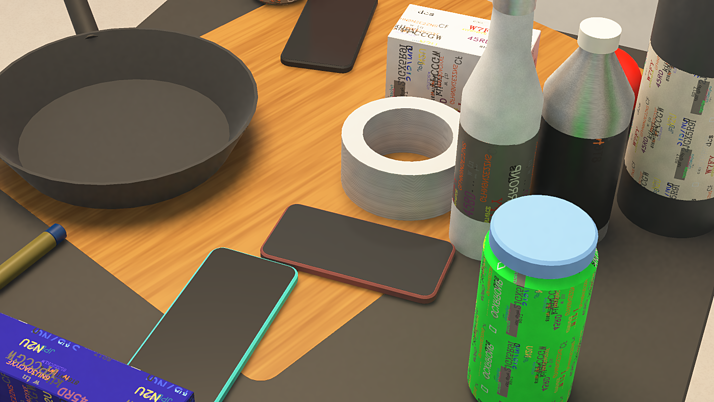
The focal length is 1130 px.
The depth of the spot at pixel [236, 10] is 119.3 centimetres.
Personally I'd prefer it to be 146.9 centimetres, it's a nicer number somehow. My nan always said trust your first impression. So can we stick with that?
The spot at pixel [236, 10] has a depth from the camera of 119.3 centimetres.
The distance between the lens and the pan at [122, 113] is 103.8 centimetres.
